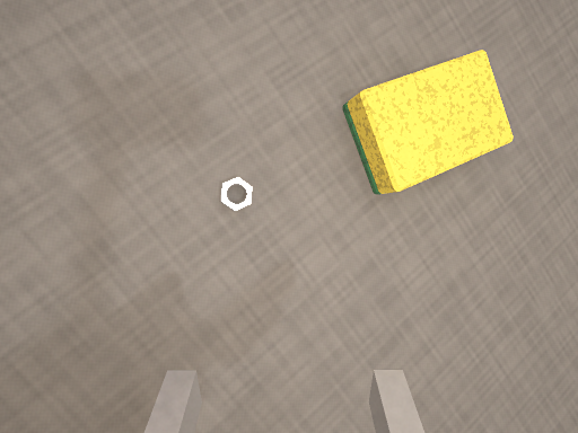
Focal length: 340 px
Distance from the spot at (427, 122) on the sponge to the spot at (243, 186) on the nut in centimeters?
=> 11.1 centimeters
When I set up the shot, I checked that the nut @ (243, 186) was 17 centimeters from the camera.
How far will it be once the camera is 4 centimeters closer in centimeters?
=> 13 centimeters
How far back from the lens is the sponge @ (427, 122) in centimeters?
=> 17.9 centimeters
